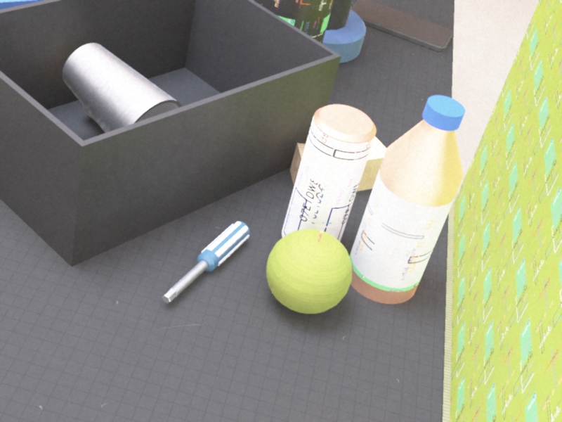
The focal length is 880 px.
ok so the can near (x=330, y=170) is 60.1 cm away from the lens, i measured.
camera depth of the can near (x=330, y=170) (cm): 60.1
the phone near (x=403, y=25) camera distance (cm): 99.4
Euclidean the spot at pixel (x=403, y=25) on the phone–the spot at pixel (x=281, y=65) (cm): 30
